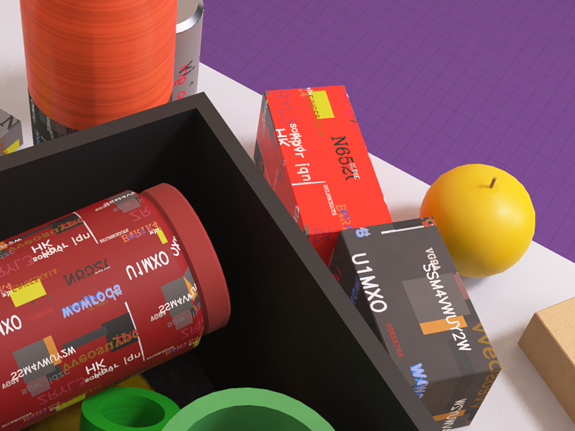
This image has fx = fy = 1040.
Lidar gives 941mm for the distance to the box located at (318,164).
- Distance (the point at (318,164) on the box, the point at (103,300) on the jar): 372mm.
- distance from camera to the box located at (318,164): 941mm.
